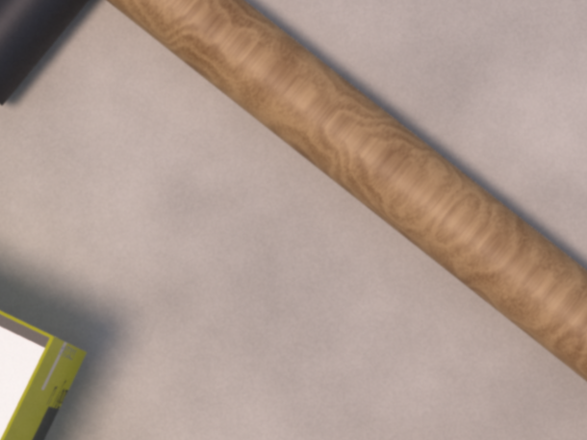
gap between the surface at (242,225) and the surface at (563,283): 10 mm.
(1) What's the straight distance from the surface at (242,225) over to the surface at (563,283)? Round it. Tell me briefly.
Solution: That 10 mm doesn't fit this picture. I'd estimate 10 cm.
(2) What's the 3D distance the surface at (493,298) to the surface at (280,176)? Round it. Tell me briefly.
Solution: My estimate is 7 cm.
